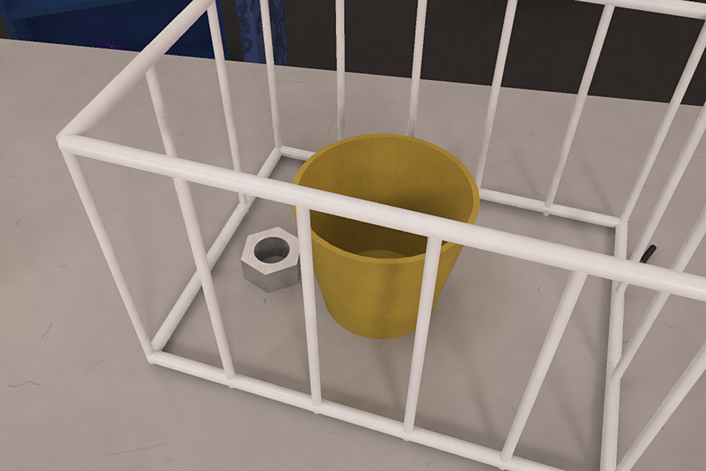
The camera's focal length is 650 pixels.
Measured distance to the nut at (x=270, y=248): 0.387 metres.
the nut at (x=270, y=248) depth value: 0.387 metres
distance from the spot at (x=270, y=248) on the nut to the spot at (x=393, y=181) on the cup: 0.084 metres
